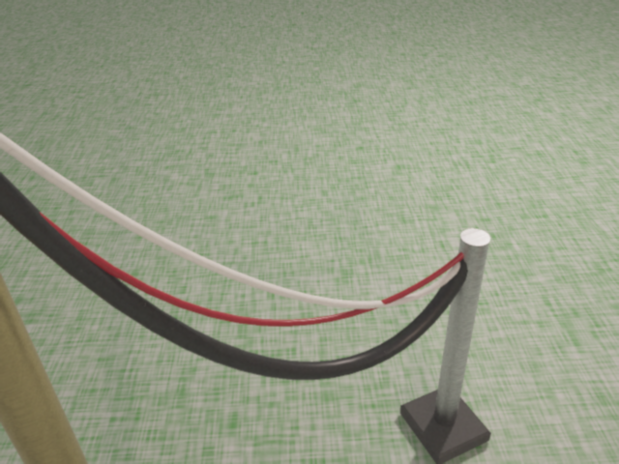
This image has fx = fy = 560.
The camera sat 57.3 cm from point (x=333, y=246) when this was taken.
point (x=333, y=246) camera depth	57.3 cm
